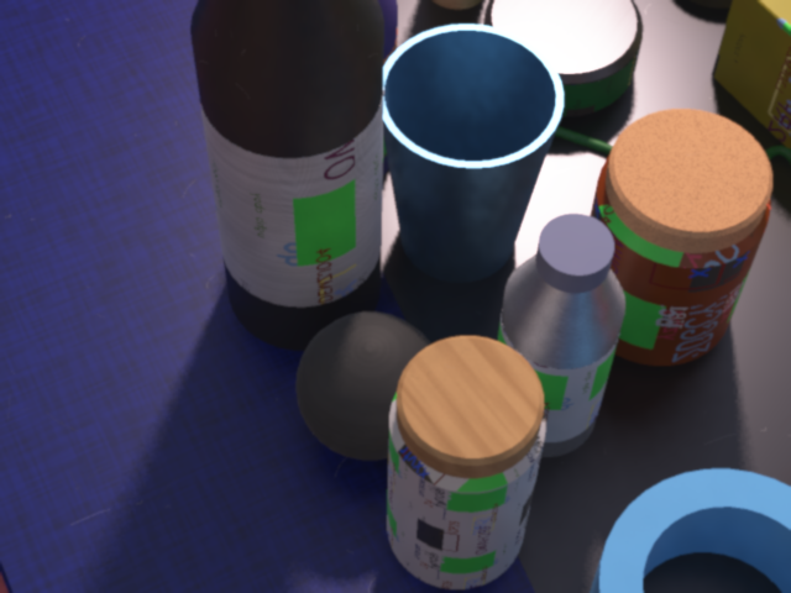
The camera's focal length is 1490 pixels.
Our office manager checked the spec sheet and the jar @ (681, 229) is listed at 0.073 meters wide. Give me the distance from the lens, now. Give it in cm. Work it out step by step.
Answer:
Physical size ≈ 7.3 cm (given)
Endpoints: (591, 210), (751, 263)
Size in pixels = √((751 − 591)² + (263 − 210)²) = 169 px
Depth = focal length × physical size ÷ size in pixels = 1490 × 7.3 ÷ 169 = 64.4 cm
